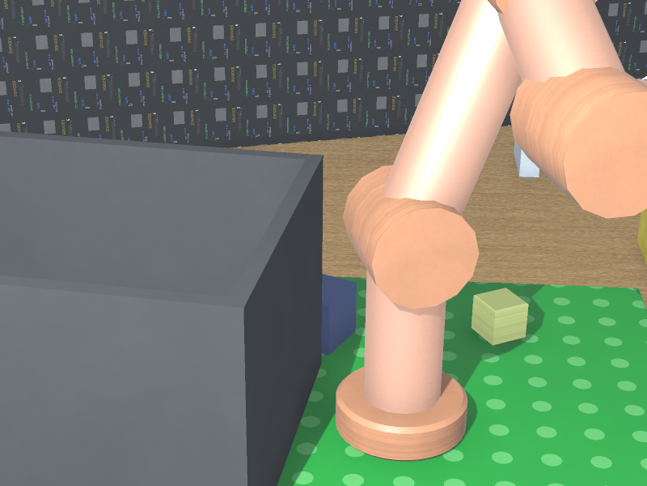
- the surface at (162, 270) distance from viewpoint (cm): 115
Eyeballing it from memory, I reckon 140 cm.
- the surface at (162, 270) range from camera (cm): 115
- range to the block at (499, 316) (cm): 120
